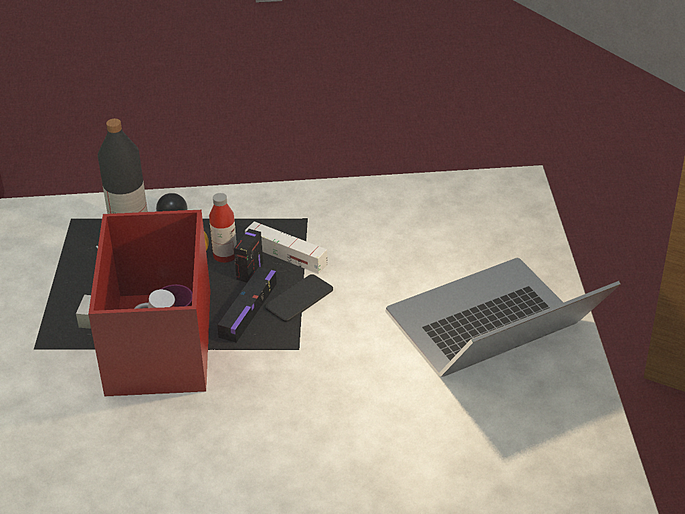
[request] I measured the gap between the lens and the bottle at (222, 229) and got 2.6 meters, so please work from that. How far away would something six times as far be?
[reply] 15.6 meters
